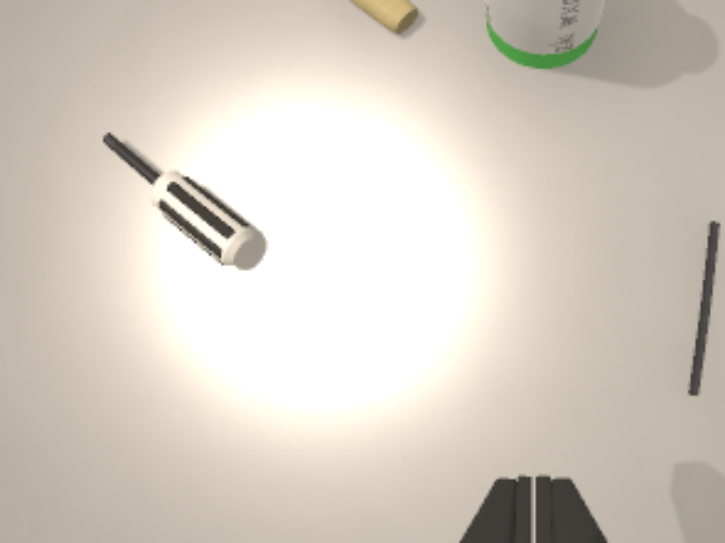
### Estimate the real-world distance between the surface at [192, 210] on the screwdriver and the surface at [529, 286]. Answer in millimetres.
about 151 mm

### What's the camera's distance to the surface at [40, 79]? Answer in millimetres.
about 333 mm

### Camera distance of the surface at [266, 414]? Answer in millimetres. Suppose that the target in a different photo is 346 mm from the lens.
about 274 mm

